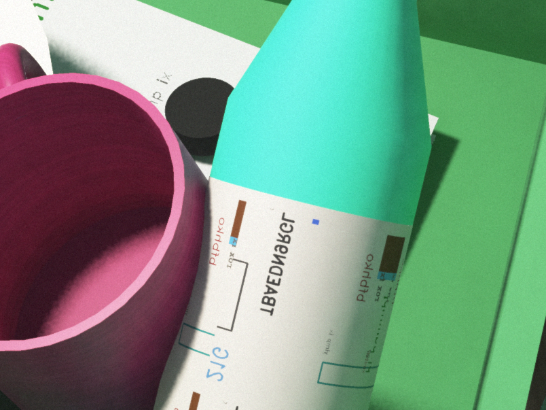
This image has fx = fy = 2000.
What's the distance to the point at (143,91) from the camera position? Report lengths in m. 0.78 m.
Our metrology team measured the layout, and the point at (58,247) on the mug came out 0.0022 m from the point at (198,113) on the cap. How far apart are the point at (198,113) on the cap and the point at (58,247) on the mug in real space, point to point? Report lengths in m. It looks closer to 0.12 m, so I'd double-check that 0.0022 m.
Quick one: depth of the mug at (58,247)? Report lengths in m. 0.65 m.
